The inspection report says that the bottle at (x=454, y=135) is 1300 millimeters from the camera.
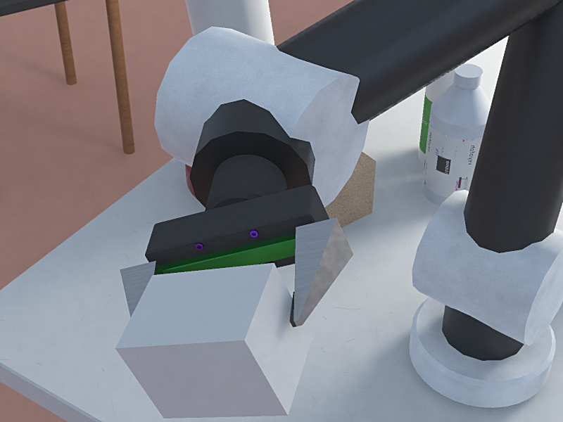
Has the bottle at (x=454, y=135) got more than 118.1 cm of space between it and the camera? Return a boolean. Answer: True
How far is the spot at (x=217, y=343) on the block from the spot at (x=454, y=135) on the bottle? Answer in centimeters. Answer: 79.7 cm.
